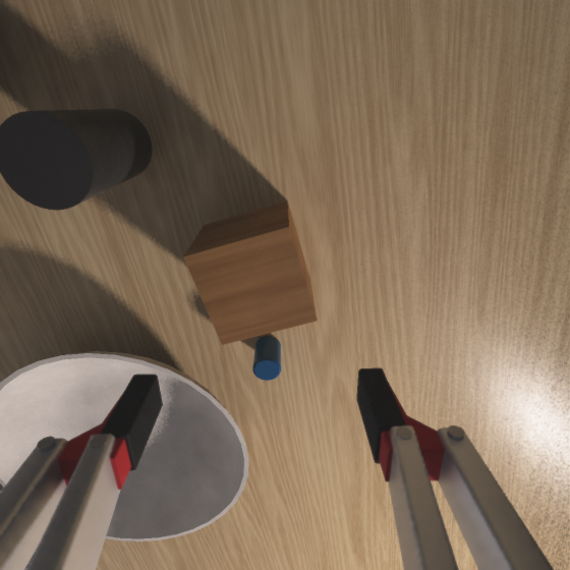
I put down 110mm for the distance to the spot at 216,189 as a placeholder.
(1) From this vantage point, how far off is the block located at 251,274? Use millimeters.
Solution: 176mm
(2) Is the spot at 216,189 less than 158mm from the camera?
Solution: no
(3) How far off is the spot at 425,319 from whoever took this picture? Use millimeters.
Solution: 246mm
